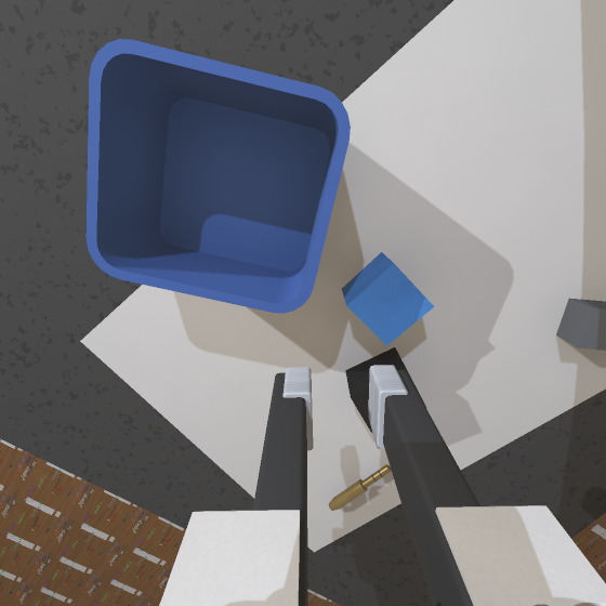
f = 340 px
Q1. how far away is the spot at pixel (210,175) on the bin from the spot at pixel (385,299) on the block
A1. 143 millimetres

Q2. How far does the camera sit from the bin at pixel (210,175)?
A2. 231 millimetres

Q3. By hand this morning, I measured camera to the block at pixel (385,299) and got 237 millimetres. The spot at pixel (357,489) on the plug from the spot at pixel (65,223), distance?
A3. 350 millimetres

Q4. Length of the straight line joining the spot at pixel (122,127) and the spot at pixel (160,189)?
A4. 66 millimetres

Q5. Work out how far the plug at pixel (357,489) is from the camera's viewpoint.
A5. 334 millimetres

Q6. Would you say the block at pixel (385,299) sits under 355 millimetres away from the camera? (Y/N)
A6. Y

